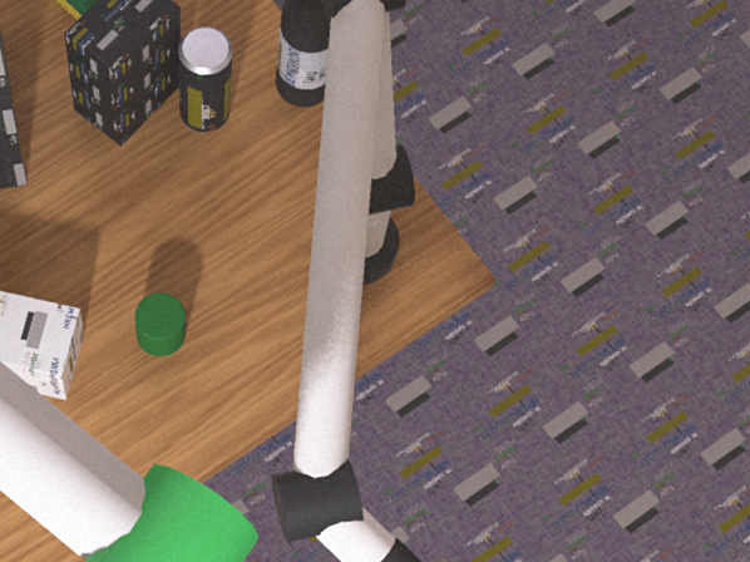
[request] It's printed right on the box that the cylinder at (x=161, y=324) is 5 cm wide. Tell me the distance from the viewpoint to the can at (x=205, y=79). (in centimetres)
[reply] 191 cm from the camera.
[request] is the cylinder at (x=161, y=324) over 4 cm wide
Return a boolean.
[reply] True
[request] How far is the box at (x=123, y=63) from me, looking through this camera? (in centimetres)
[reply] The camera is 187 cm from the box at (x=123, y=63).
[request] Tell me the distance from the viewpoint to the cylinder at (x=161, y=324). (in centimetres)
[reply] The camera is 190 cm from the cylinder at (x=161, y=324).
